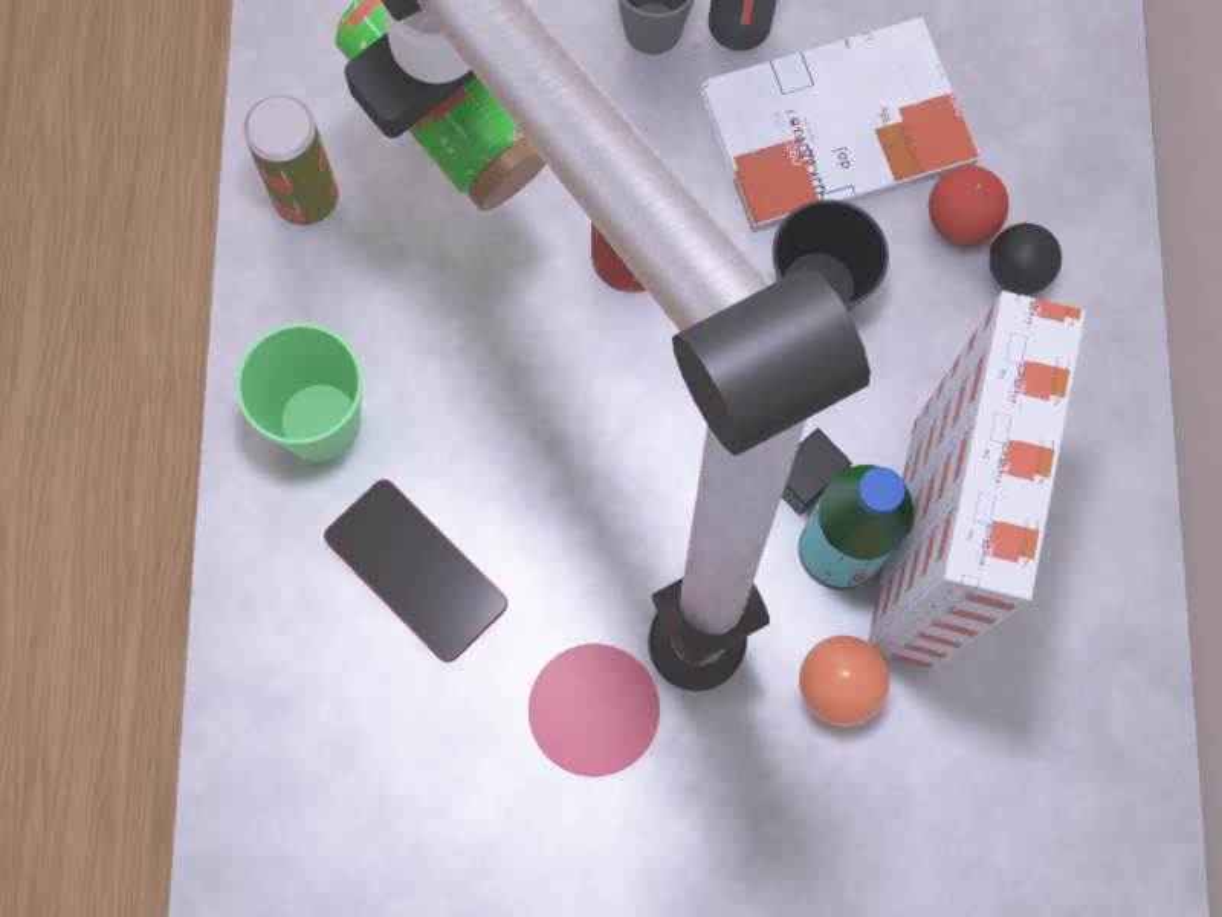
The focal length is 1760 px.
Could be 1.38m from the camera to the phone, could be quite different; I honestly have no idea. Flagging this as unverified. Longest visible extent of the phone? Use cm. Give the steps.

Depth ≈ 134.1 cm
Opposite edges: (351, 506), (480, 634)
Apparent span = √((480 − 351)² + (634 − 506)²) = 182 px
Real span = depth × apparent span ÷ focal length = 134.1 × 182 ÷ 1760 = 13.9 cm
